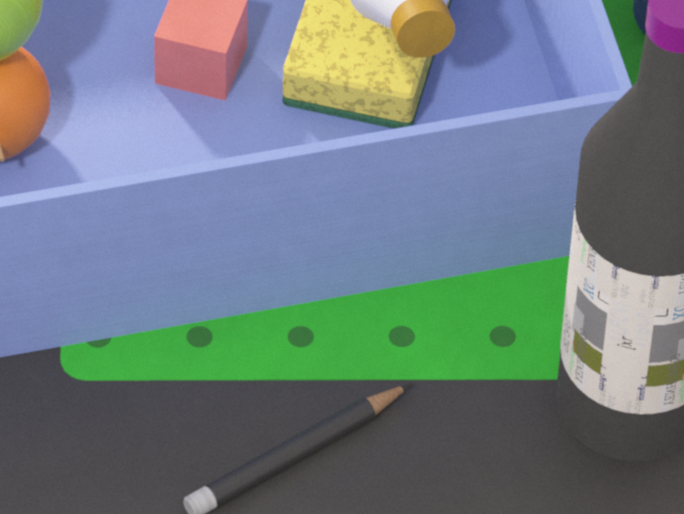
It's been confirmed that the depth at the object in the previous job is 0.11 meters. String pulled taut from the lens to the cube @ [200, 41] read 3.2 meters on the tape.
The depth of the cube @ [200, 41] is 3.2 meters.
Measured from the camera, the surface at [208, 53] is 3.2 meters away.
